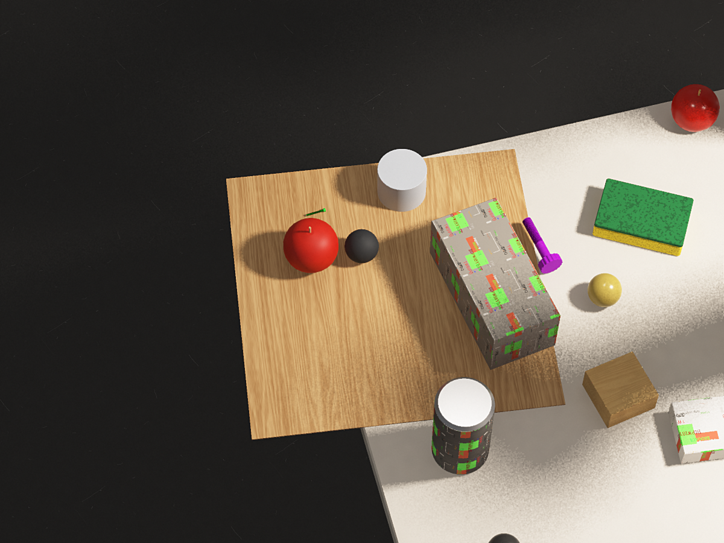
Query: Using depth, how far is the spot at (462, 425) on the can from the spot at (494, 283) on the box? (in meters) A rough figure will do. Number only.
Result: 0.2
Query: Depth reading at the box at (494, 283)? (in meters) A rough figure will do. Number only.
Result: 2.1
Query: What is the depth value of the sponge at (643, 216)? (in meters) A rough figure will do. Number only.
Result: 2.2
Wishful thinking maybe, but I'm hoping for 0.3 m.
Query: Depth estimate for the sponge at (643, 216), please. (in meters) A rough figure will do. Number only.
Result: 2.2
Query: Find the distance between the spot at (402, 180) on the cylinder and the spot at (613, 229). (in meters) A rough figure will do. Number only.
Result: 0.3
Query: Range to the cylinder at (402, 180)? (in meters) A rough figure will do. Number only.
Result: 2.2
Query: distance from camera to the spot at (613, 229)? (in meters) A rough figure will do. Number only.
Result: 2.2
